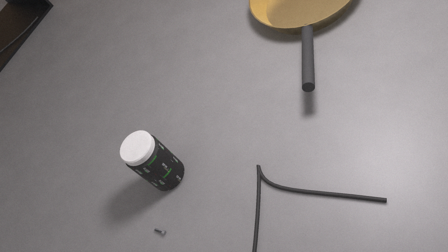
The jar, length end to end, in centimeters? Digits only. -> 13
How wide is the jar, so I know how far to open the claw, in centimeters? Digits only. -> 6.5
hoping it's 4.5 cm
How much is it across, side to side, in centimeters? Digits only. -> 6.5
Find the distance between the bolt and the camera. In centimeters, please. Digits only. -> 69.3
